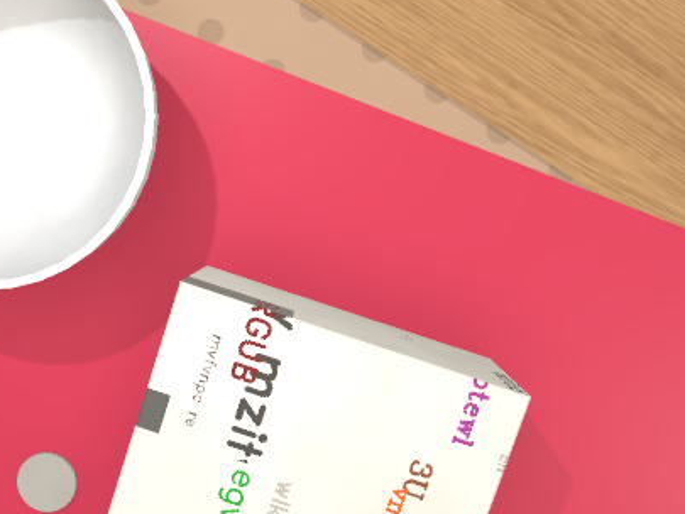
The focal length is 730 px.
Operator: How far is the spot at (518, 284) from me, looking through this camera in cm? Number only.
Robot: 29.5
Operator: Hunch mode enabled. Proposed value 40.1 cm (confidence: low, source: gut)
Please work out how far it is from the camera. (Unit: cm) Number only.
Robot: 29.5
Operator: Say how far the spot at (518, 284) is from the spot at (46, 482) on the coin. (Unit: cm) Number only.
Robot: 21
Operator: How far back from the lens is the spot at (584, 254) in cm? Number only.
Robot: 29.5
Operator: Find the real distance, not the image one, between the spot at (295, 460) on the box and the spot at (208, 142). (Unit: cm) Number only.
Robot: 12.9
